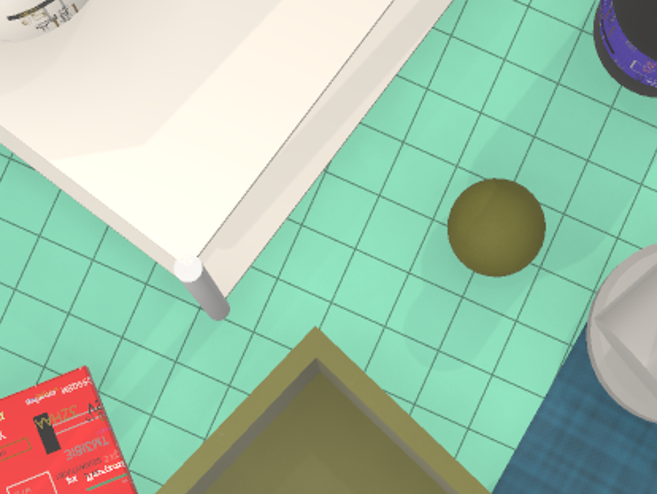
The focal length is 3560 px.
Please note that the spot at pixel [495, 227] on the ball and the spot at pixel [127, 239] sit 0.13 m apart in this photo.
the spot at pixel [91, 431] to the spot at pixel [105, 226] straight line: 0.07 m
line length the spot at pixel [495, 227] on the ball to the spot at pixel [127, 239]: 0.13 m
